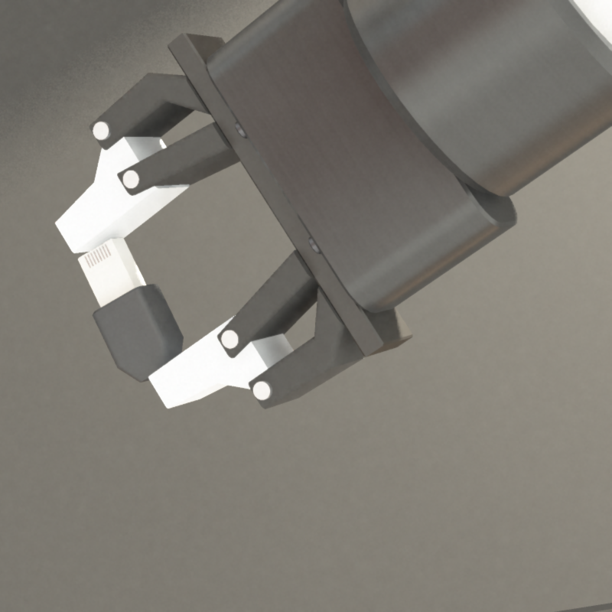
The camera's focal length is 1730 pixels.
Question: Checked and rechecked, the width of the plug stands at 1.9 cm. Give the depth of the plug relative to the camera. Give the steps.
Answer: Physical span ≈ 1.9 cm, as given
Edges: (97, 325), (162, 293)
Span in pixels = √((162 − 97)² + (325 − 293)²) = 72 px
Depth = focal length × physical span / span in pixels = 1730 × 1.9 / 72 = 45.7 cm
